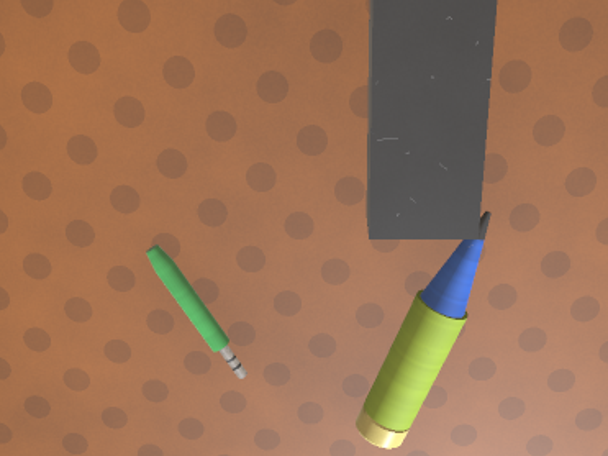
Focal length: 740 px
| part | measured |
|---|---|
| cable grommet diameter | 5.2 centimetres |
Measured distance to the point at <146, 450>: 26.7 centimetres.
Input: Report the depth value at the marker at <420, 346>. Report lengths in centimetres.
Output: The marker at <420, 346> is at a depth of 22.8 centimetres.
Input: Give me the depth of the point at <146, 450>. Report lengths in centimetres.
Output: Measured from the camera, the point at <146, 450> is 26.7 centimetres away.
